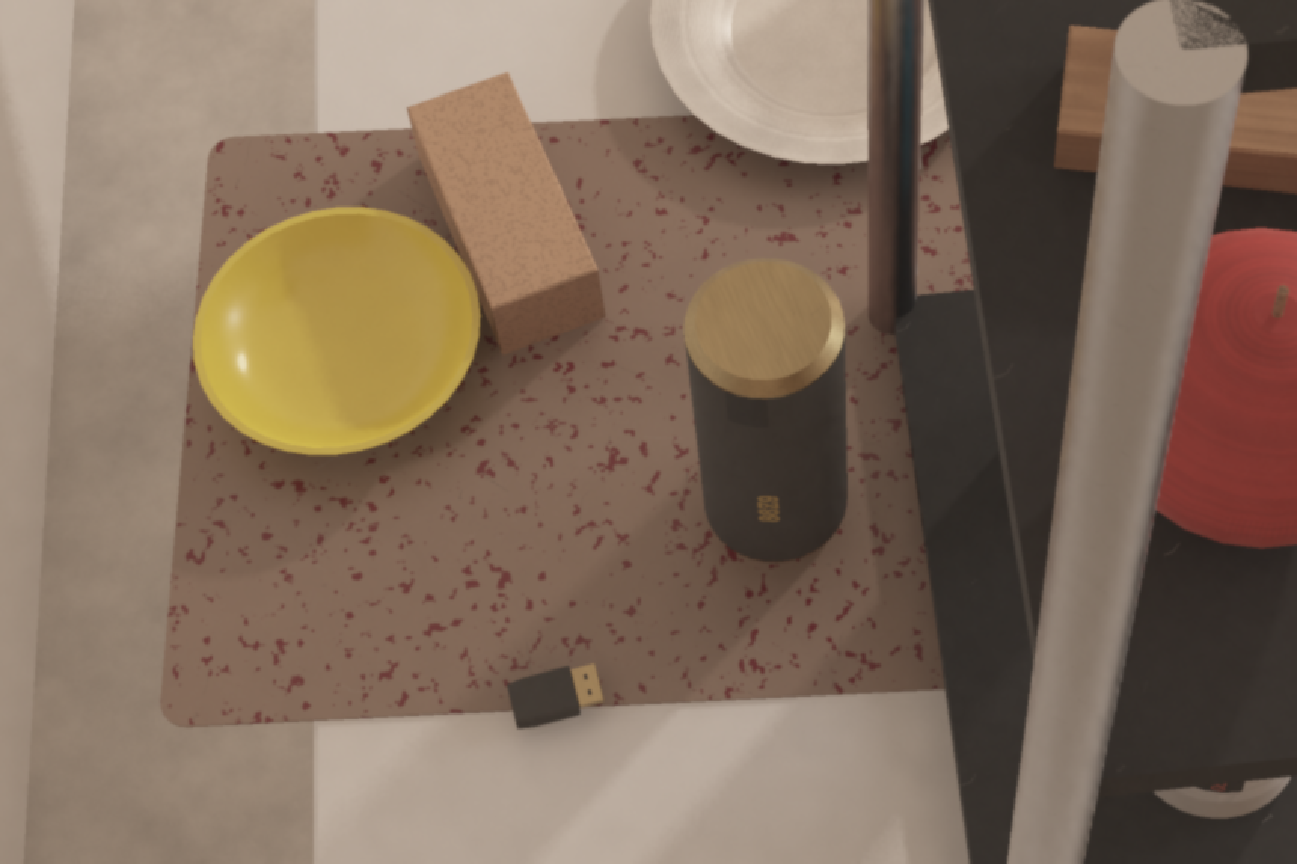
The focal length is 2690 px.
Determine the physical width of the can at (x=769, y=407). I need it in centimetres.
5.1 centimetres
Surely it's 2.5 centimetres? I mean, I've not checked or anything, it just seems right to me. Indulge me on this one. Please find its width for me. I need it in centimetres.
5.1 centimetres
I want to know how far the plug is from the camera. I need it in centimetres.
95.1 centimetres
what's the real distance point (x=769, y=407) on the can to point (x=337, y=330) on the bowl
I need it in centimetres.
23.1 centimetres
